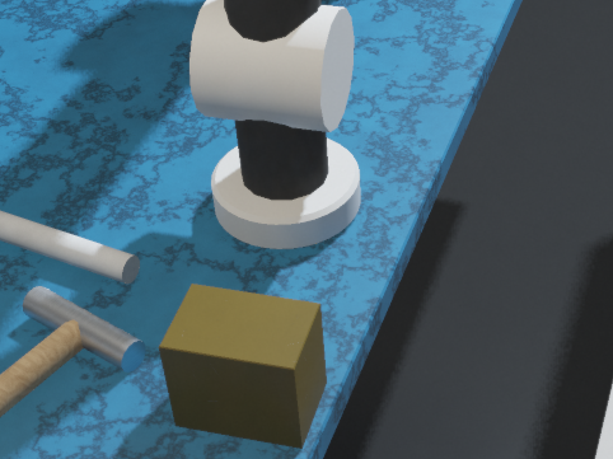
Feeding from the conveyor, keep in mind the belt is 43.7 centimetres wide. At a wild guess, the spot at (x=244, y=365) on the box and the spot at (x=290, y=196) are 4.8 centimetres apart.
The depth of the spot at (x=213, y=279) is 102.9 centimetres.
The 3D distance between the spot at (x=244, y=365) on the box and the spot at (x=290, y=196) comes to 24 centimetres.
